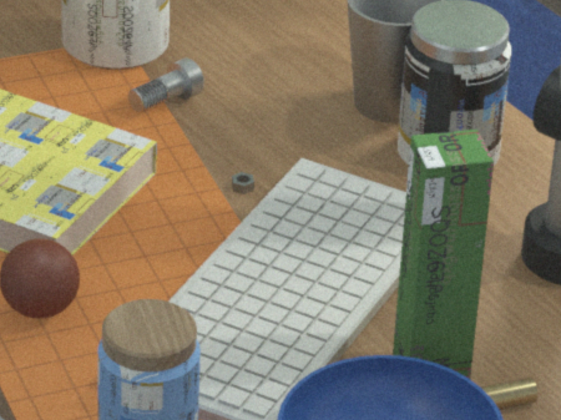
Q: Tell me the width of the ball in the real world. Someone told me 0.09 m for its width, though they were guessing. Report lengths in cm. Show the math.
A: Depth ≈ 184.7 cm
Endpoints: (11, 306), (66, 251)
Apparent span = √((66 - 11)² + (306 - 251)²) = 78 px
Focal length ≈ 2630 px
Actual span = depth × apparent span / focal length = 184.7 × 78 / 2630 = 5.5 cm
